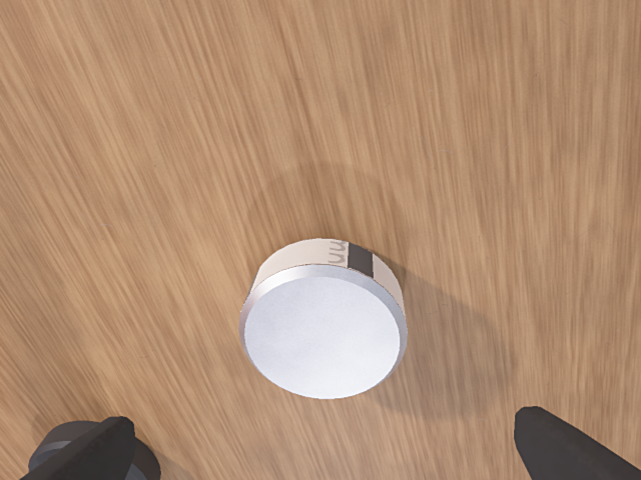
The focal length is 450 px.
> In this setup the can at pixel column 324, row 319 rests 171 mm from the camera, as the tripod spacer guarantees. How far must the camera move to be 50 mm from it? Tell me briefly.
Going by the figure you gave, it's 121 mm.
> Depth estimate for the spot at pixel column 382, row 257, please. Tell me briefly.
That's 188 mm.
